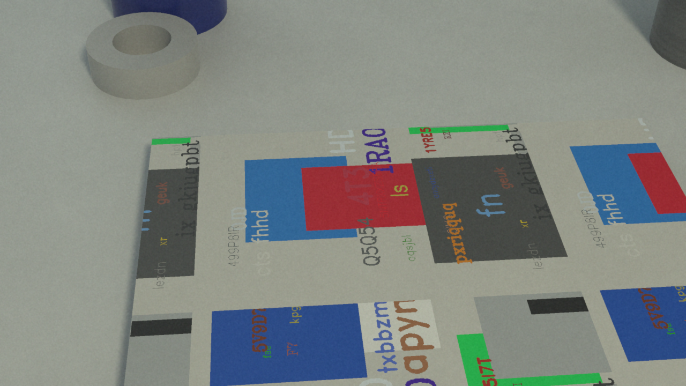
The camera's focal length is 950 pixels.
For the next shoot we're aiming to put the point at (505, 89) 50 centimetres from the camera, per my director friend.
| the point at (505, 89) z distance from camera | 52 centimetres |
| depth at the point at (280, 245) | 40 centimetres |
